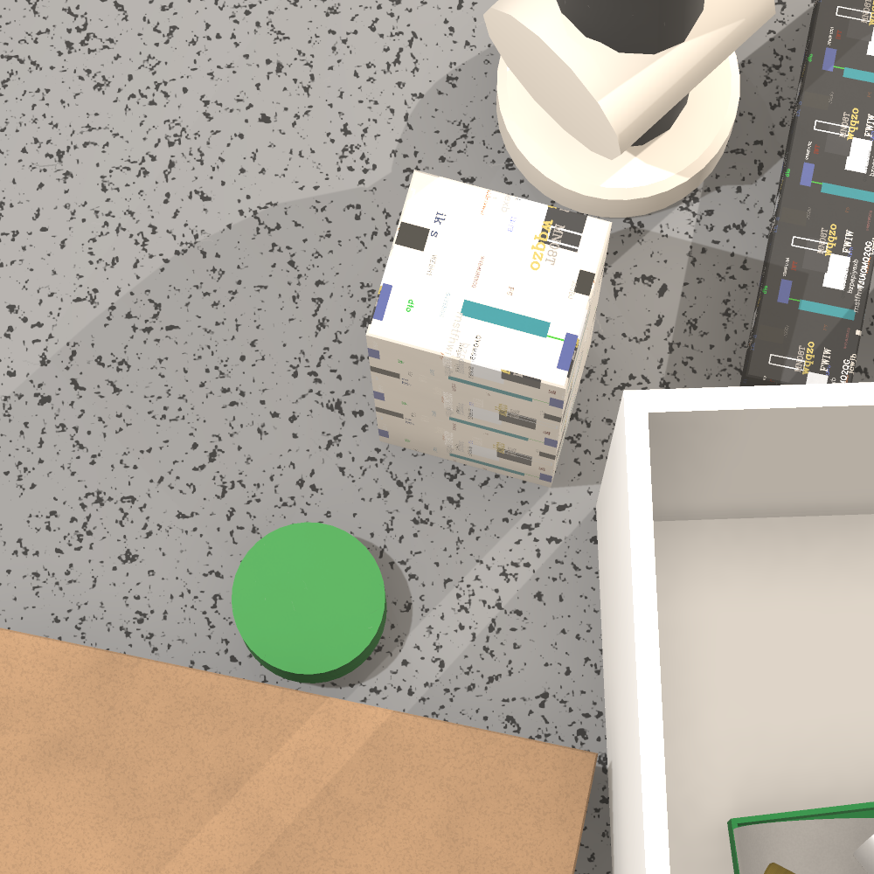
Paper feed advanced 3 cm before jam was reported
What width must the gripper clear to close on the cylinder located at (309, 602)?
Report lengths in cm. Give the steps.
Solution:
Depth: about 123.5 cm
Opposite edges: (242, 636), (378, 568)
Span in the image = sqrt((378 - 242)^2 + (636 - 568)^2) = 152 px
Focal length: about 3010 px
Physical span = depth * span in the image / focal length = 123.5 * 152 / 3010 = 6.2 cm
